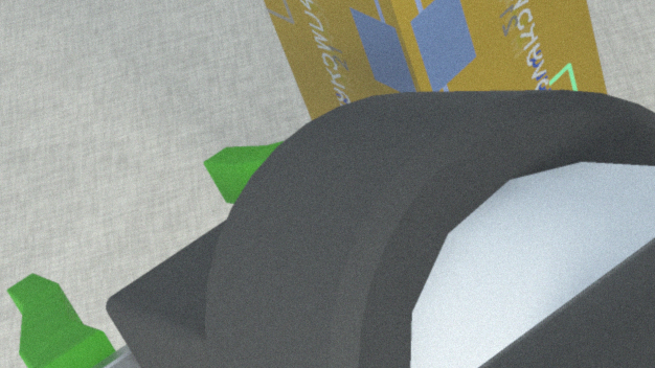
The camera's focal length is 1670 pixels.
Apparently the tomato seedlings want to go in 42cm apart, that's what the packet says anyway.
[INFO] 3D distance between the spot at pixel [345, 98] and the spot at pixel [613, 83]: 17.3cm
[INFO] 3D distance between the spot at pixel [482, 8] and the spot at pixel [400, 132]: 26.2cm
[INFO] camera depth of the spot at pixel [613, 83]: 66.6cm
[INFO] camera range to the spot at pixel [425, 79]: 48.9cm
